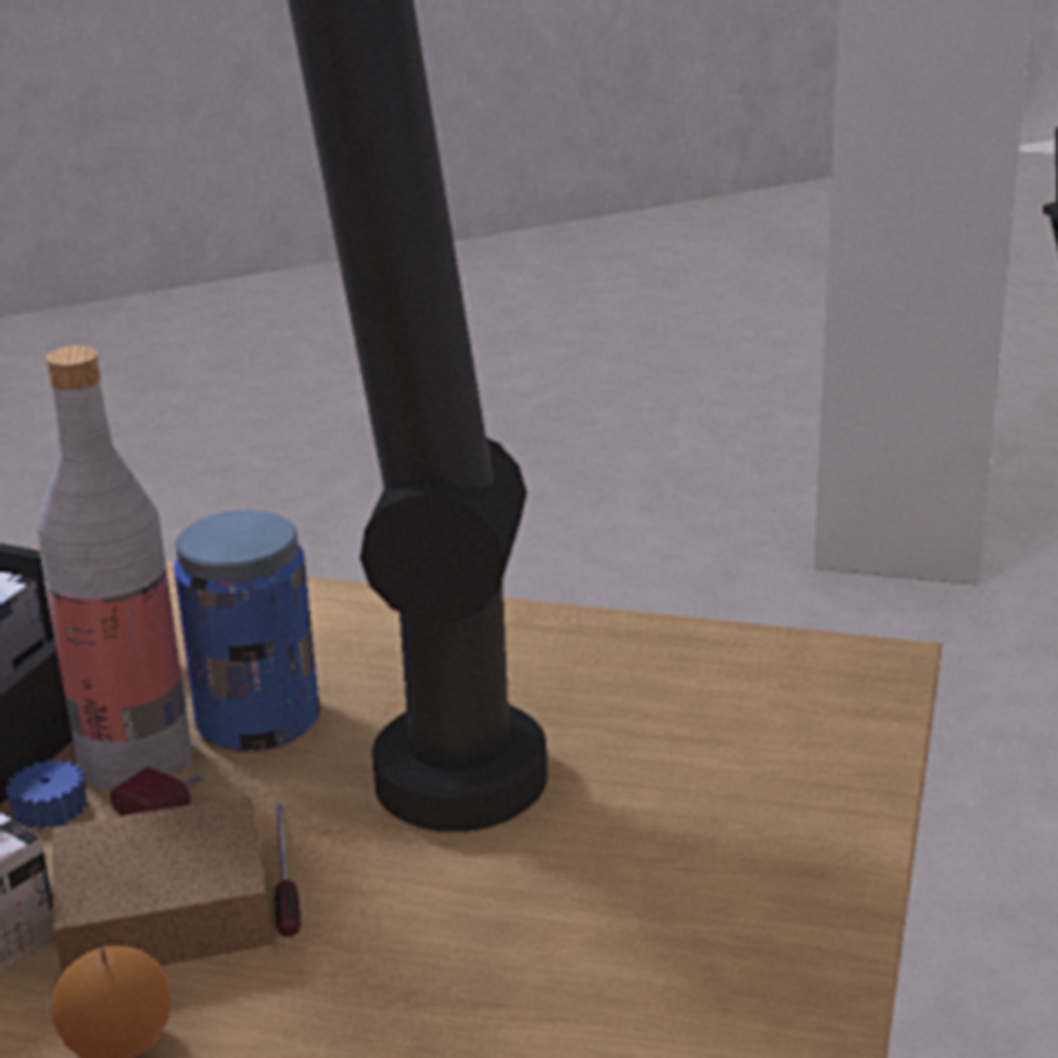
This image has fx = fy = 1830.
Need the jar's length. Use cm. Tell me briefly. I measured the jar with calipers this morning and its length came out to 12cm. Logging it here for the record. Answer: Using the given value, 12 cm.
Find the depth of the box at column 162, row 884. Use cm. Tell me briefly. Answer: 78.8 cm.
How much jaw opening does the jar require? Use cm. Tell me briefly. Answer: 6 cm
